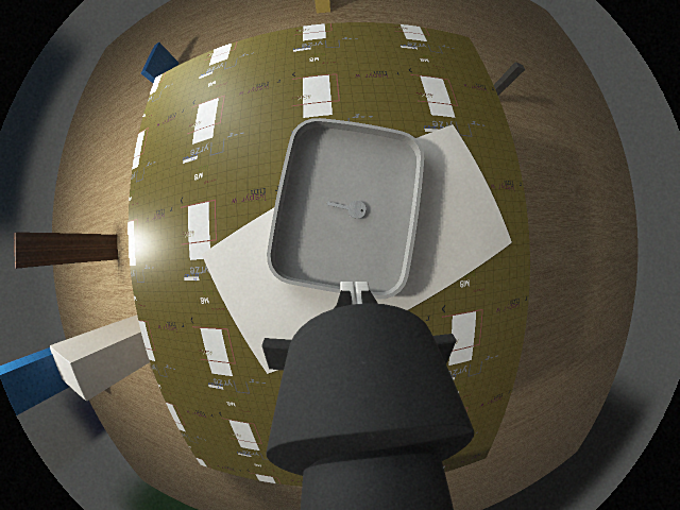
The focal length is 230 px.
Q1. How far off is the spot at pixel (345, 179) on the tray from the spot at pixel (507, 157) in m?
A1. 0.331 metres

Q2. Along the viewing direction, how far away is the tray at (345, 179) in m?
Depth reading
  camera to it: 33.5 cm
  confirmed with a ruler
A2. 0.335 metres

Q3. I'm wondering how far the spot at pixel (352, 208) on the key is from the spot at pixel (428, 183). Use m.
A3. 0.135 metres

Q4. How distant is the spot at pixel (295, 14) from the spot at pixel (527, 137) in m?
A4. 2.272 metres

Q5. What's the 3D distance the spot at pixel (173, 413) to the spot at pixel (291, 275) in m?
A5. 0.531 metres

